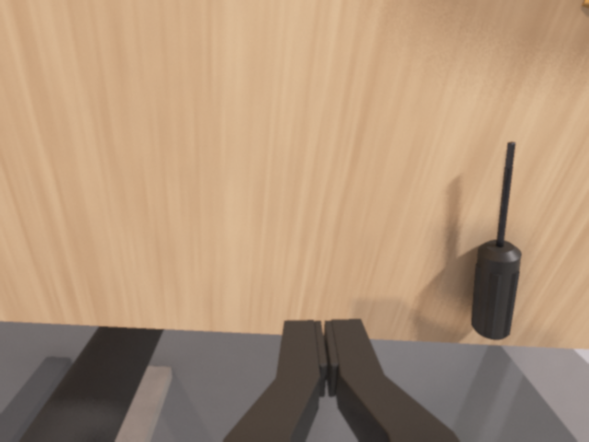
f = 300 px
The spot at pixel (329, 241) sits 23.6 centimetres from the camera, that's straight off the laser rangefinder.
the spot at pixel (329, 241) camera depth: 23.6 centimetres.
